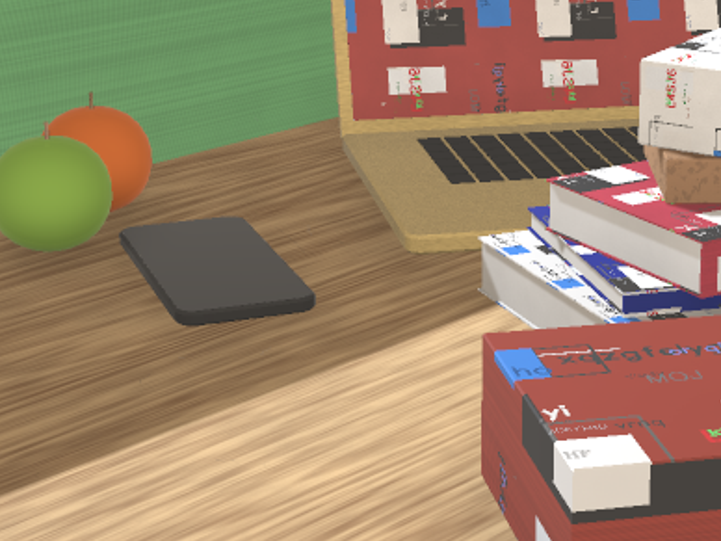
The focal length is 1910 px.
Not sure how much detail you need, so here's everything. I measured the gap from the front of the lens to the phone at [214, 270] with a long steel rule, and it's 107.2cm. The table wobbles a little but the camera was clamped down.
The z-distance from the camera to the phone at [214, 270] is 107.2cm.
